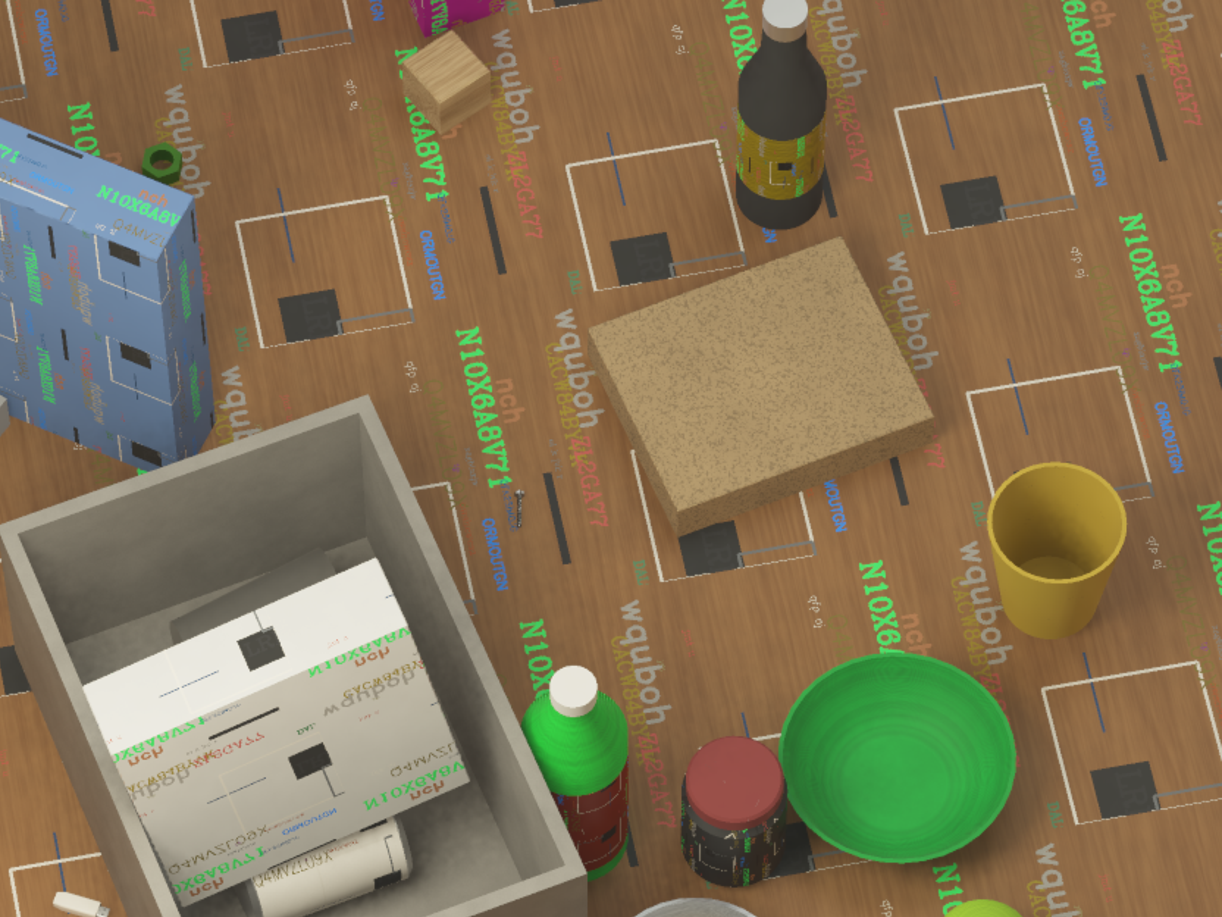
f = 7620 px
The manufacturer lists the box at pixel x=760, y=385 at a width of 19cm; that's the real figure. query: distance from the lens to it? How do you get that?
Physical size = 19.0 cm, as given
Opposite edges: (627, 435), (891, 336)
Apparent size = √((891 - 627)² + (435 - 336)²) = 282 px
Depth = focal length × physical size / apparent size = 7620 × 19.0 / 282 = 513.4 cm
